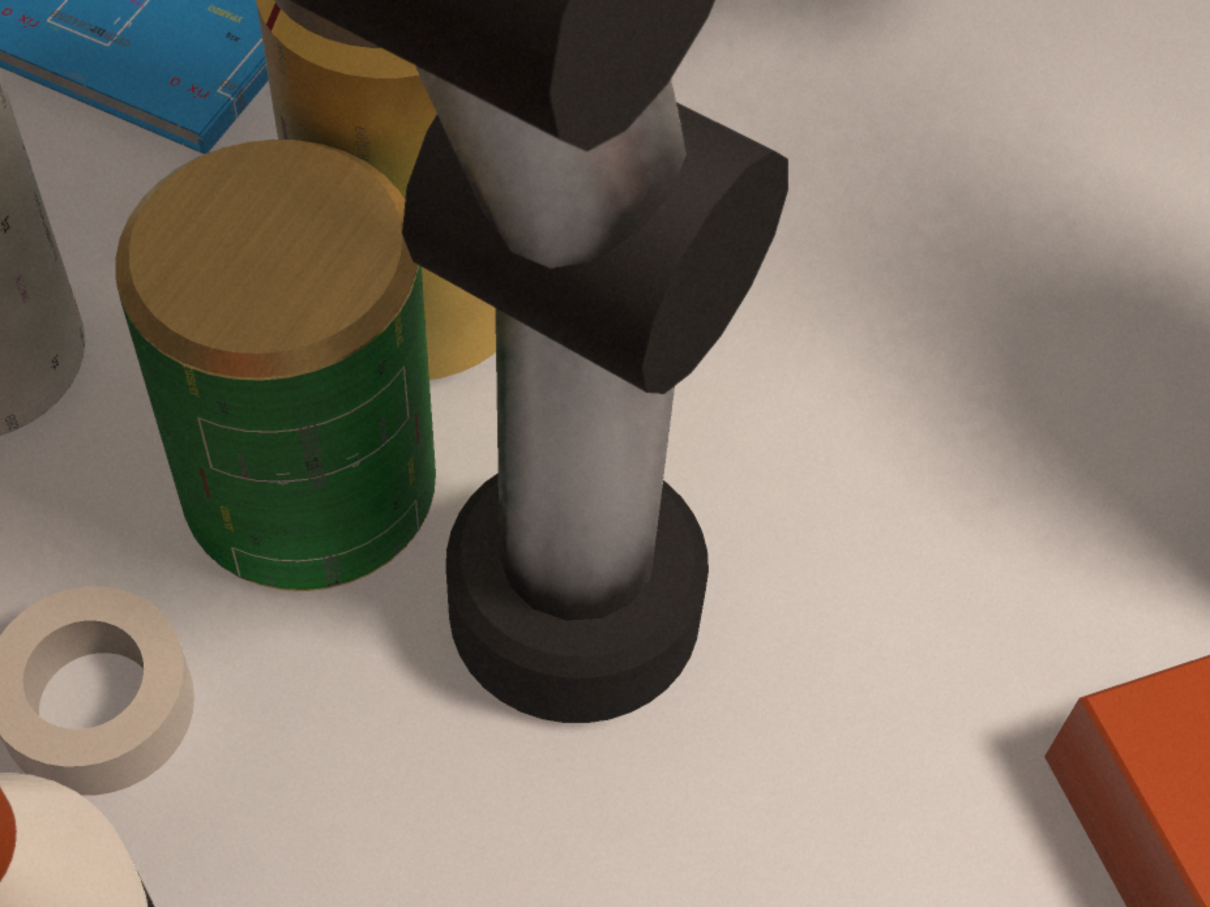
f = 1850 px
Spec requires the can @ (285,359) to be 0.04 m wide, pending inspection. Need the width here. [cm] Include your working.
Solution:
Distance from the camera ≈ 45.7 cm
Edges: (150, 399), (424, 330)
Span in pixels = √((424 − 150)² + (399 − 330)²) = 283 px
Physical span = distance from the camera × span in pixels / focal length = 45.7 × 283 / 1850 = 7.0 cm
